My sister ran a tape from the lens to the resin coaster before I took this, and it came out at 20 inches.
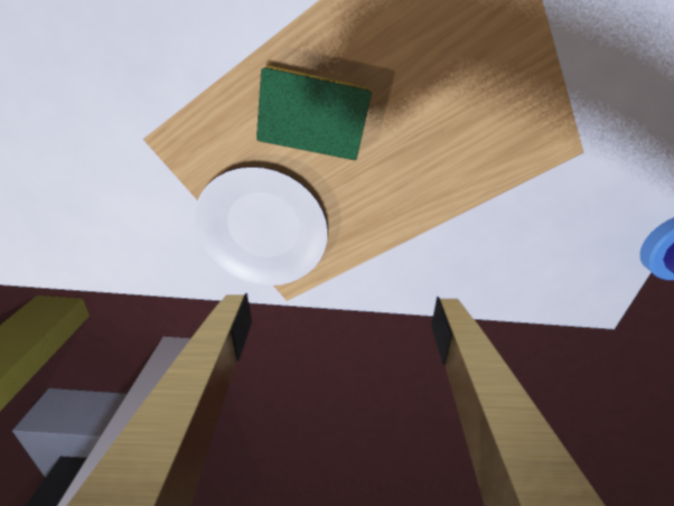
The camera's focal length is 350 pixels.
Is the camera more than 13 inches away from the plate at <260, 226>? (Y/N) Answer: Y
